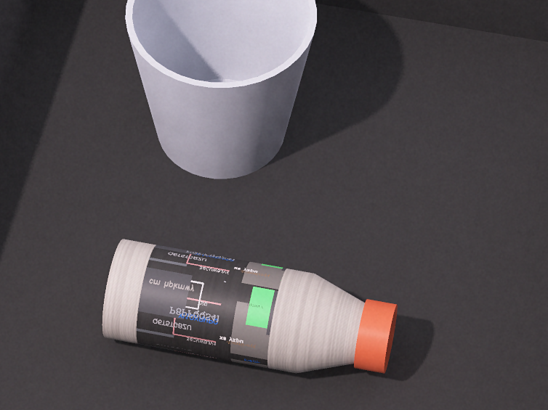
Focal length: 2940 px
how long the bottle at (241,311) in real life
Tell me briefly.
The longest visible dimension of the bottle at (241,311) is 12cm.
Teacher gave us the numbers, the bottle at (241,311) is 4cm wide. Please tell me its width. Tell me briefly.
The true width of the bottle at (241,311) is 4cm.
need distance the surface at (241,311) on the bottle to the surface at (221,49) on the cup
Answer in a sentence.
The 3D distance between the surface at (241,311) on the bottle and the surface at (221,49) on the cup comes to 15cm.
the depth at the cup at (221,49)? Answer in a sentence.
The range from the camera to the cup at (221,49) is 125cm.
